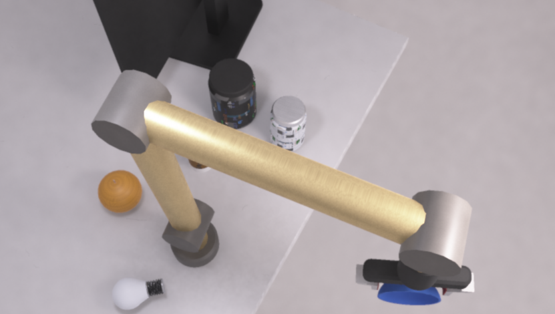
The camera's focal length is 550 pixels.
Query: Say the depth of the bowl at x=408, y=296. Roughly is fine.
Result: In camera coordinates, the bowl at x=408, y=296 has a depth of 32 inches.
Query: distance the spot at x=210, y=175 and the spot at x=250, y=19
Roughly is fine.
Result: The spot at x=210, y=175 and the spot at x=250, y=19 are 15 inches apart.
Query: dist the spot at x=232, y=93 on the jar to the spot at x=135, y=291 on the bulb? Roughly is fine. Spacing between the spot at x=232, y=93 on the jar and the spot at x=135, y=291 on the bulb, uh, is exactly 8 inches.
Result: The distance from the spot at x=232, y=93 on the jar to the spot at x=135, y=291 on the bulb is 8 inches.
